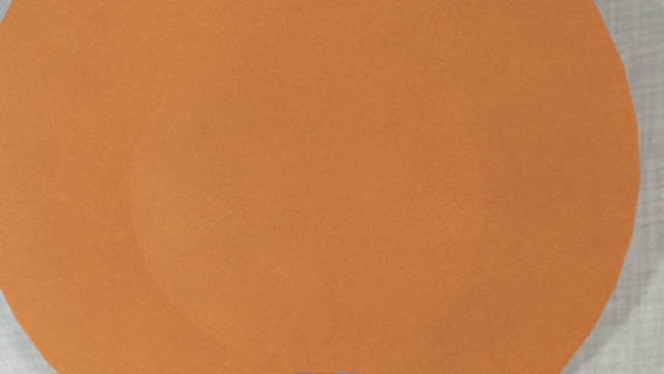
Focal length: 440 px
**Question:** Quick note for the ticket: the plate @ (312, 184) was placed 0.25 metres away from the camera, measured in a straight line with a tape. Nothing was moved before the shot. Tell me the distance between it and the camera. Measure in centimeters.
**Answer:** Measured from the camera, the plate @ (312, 184) is 25 cm away.

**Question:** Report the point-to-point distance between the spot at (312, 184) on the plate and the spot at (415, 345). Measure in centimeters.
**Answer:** As the crow flies, the spot at (312, 184) on the plate to the spot at (415, 345) is 12.1 cm.

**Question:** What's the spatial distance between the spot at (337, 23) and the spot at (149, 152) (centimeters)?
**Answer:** In the real scene, the spot at (337, 23) and the spot at (149, 152) are separated by 12.3 cm, point to point.

